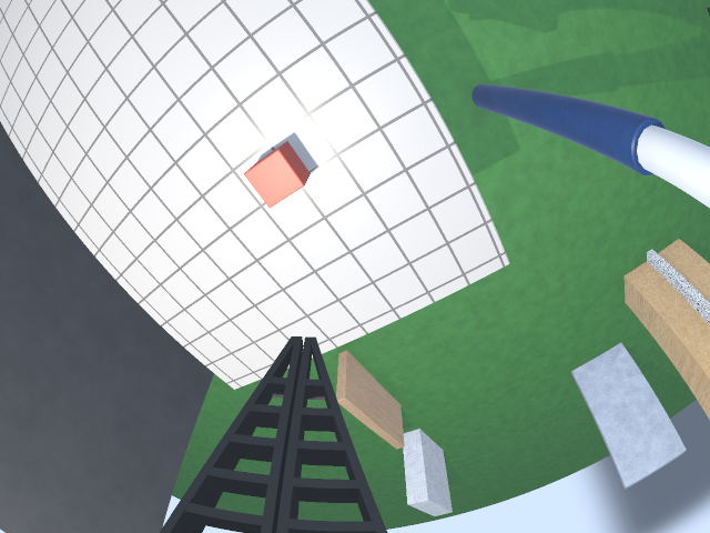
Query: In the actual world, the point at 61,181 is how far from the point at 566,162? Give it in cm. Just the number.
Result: 151.3
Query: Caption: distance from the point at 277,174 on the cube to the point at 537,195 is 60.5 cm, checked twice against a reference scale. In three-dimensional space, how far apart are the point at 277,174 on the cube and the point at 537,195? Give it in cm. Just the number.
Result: 60.5
